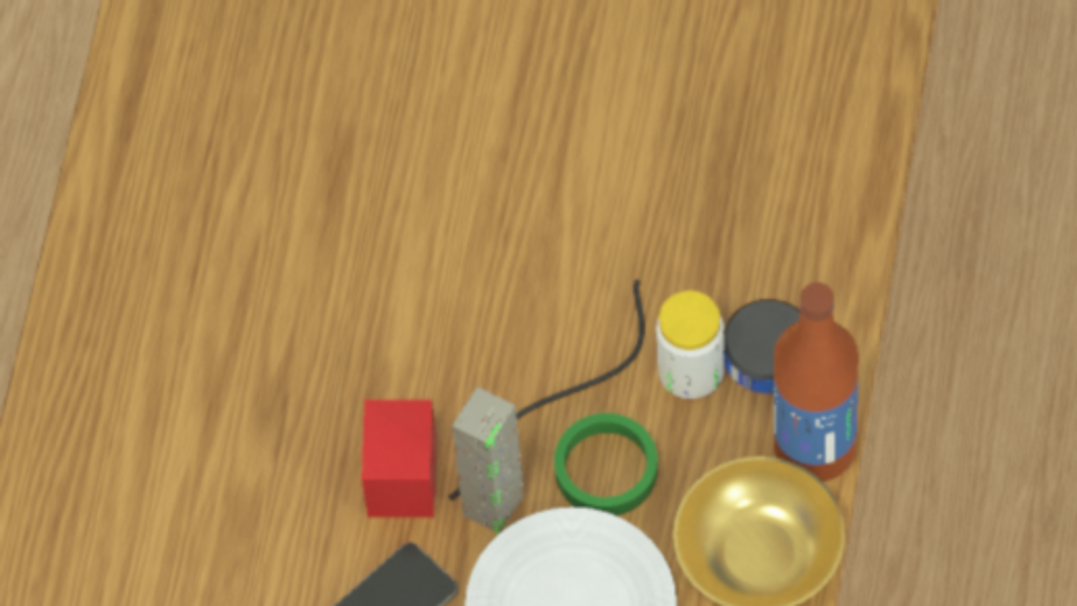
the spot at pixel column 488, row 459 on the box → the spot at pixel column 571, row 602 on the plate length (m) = 0.18
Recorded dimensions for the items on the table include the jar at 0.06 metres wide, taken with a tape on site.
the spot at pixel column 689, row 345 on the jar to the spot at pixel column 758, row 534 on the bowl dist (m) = 0.19
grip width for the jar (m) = 0.06
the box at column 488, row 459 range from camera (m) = 5.13
